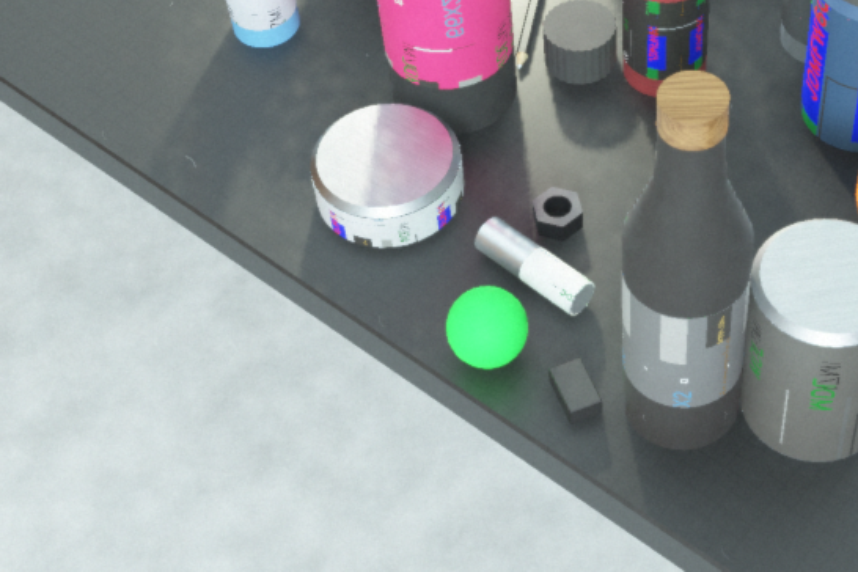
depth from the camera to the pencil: 1055 mm
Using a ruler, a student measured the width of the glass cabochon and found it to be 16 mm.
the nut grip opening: 27 mm
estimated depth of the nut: 956 mm
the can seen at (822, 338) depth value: 766 mm
